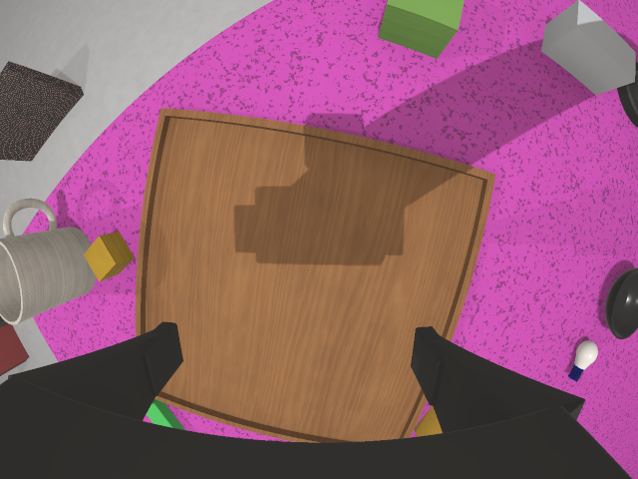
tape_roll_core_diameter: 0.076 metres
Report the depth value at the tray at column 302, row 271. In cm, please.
about 27.2 centimetres
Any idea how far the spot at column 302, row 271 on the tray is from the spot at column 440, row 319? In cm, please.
about 13.7 centimetres
